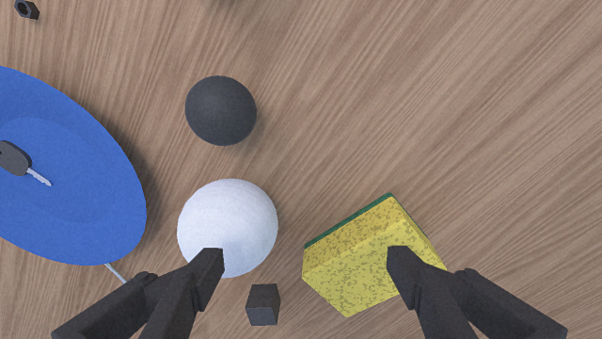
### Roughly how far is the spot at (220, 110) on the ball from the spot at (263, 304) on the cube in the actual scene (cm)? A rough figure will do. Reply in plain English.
~18cm

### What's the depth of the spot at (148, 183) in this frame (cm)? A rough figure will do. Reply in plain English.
Roughly 20cm.

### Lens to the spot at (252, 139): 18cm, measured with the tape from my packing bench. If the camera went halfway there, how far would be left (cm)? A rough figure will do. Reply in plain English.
That comes to 9cm.

